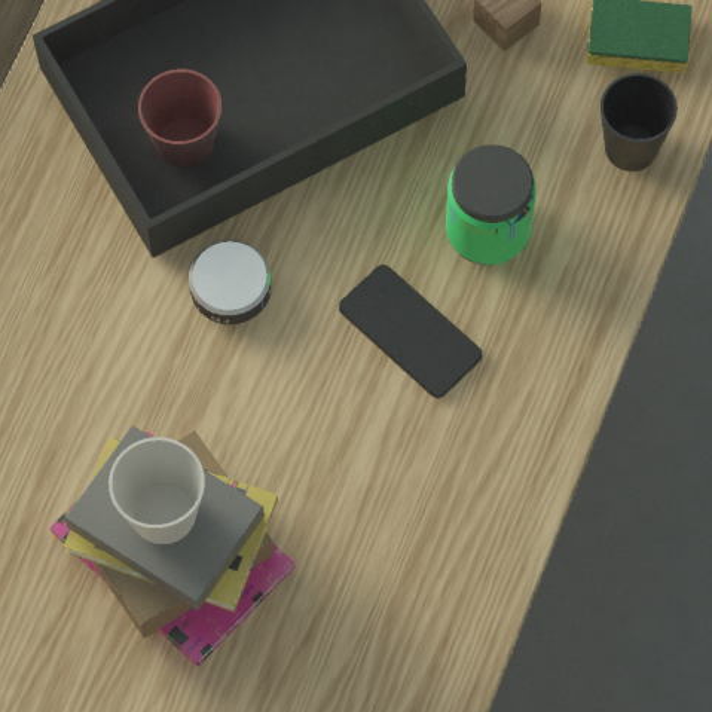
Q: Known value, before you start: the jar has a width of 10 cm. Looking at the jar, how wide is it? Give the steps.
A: Actual size: about 10.0 cm (your figure)
So the width is 10.0 cm.
